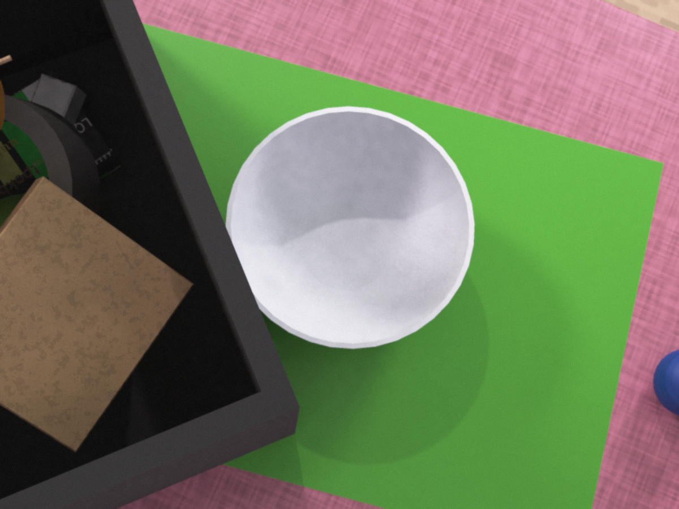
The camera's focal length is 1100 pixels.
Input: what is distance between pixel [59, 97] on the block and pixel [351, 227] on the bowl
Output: 198 millimetres.
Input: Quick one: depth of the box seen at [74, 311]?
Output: 527 millimetres.
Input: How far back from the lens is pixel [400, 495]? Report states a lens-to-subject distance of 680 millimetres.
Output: 680 millimetres.
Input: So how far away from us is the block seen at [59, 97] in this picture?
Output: 664 millimetres.
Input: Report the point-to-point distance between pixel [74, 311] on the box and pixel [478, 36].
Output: 359 millimetres.
